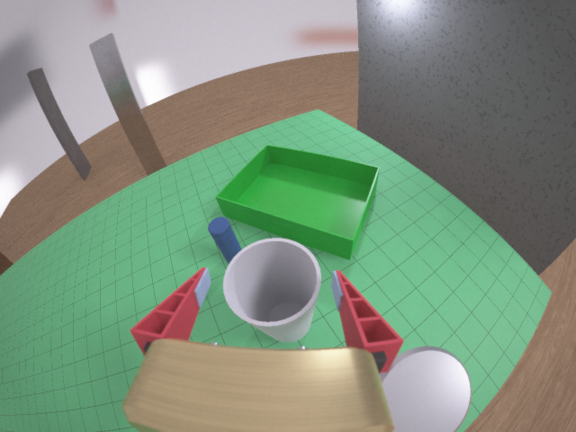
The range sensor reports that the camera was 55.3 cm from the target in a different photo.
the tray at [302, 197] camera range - 37.5 cm
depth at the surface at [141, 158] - 148.9 cm
